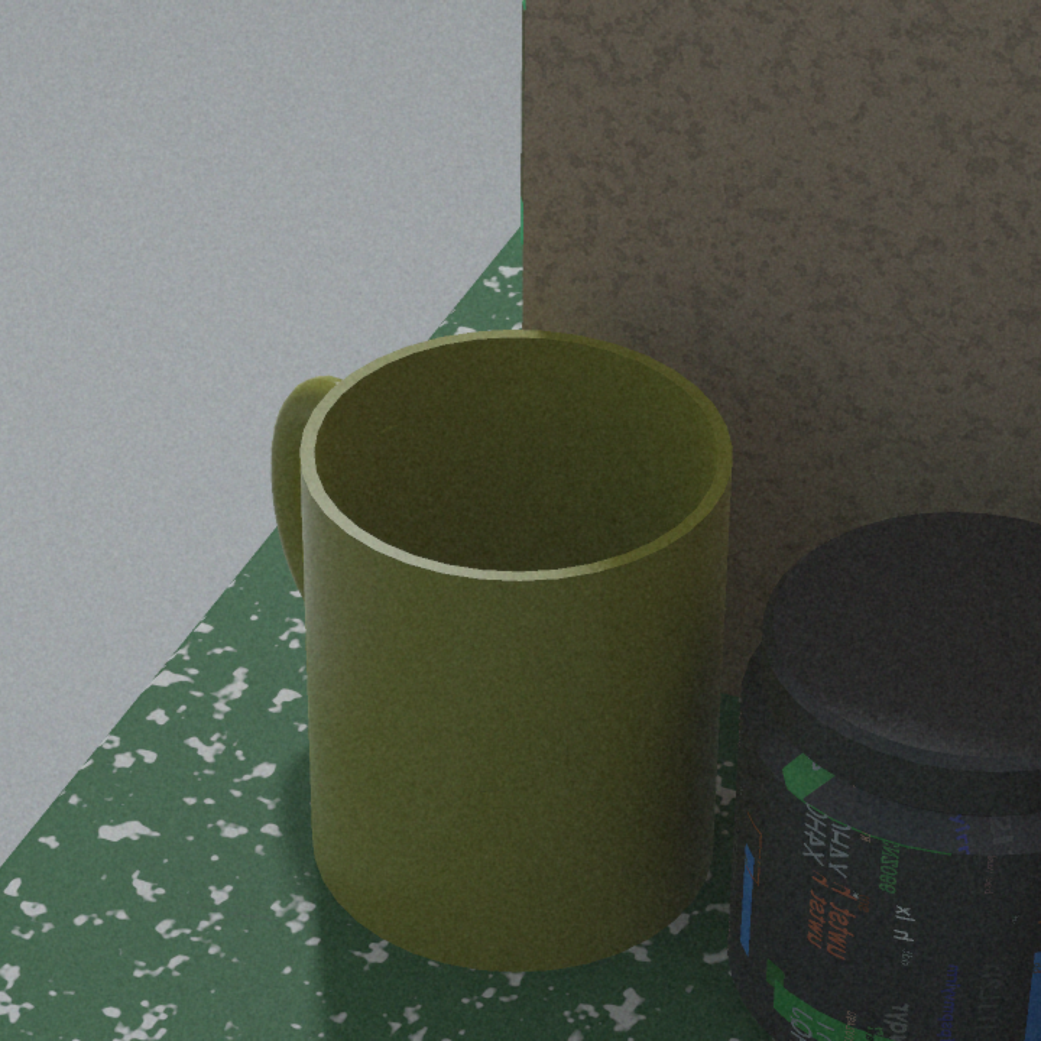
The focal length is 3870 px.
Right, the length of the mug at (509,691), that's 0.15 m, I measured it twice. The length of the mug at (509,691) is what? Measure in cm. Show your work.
Real size = 15.0 cm (your figure)
No estimate is needed, so the answer is 15.0 cm.
